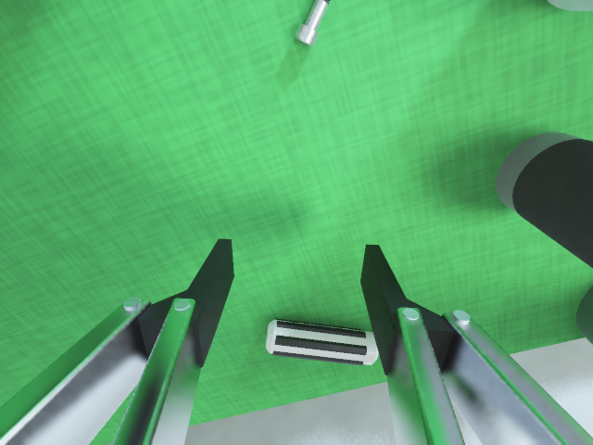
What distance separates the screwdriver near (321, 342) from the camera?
Approximately 20.4 cm.
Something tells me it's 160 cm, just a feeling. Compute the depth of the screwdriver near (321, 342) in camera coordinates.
That's 20.4 cm.
